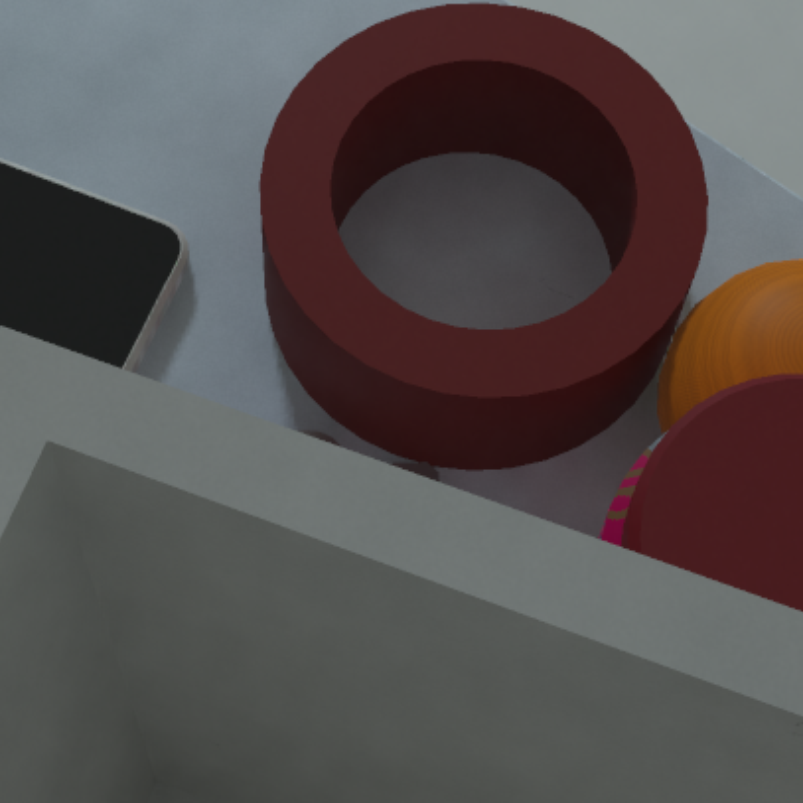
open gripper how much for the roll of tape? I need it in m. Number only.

0.108

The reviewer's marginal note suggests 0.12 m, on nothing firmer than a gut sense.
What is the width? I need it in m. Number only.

0.108

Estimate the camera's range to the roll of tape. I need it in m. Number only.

0.535

